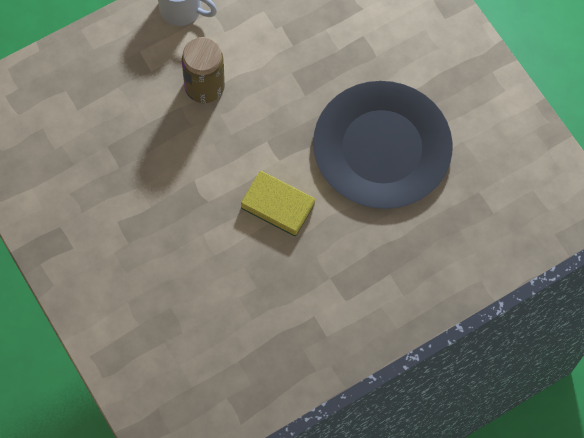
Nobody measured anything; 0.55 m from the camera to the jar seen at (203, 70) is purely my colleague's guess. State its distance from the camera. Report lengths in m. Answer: 2.45 m.
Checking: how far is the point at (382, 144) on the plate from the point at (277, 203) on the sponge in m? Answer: 0.21 m.
